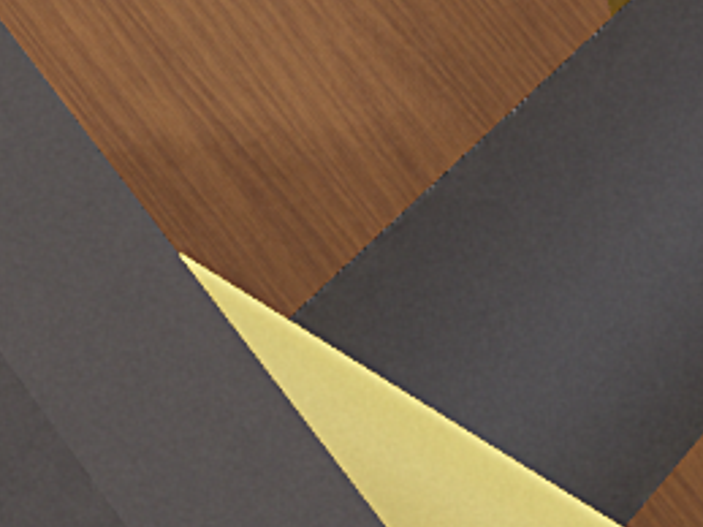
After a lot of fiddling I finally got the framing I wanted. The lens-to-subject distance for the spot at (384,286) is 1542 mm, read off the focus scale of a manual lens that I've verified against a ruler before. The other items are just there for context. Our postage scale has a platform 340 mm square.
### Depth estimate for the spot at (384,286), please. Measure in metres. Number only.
1.542

